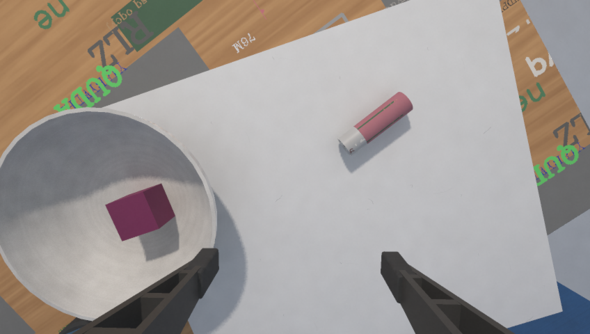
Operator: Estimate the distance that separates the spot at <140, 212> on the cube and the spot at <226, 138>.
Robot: 9.9 cm
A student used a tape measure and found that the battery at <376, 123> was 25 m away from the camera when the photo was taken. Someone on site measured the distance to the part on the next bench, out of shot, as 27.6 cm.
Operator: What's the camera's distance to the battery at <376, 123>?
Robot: Roughly 25.2 cm. The 25 m figure must have the wrong number or unit.
